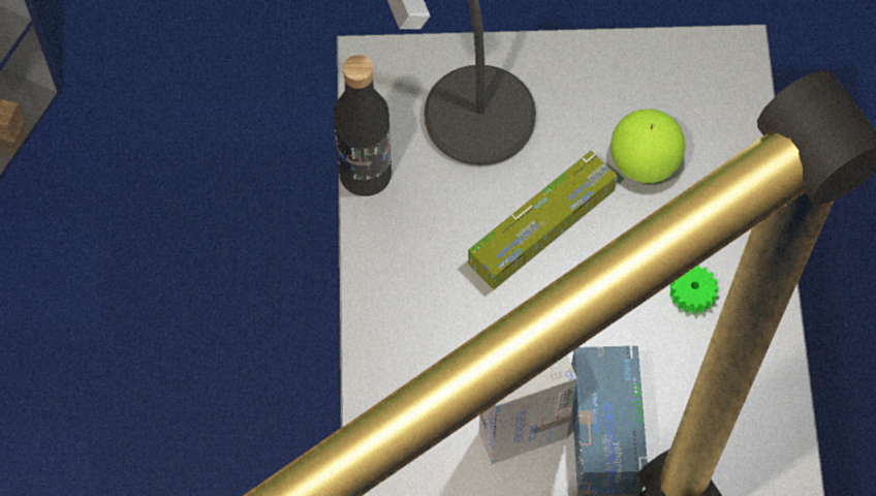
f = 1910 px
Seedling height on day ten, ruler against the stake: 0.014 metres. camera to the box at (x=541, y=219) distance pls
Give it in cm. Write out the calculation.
Physical size ≈ 19.0 cm
Endpoints: (478, 272), (607, 166)
Apparent size = √((607 - 478)² + (272 - 166)²) = 167 px
Depth = focal length · physical size / apparent size = 1910 · 19.0 / 167 = 217.3 cm
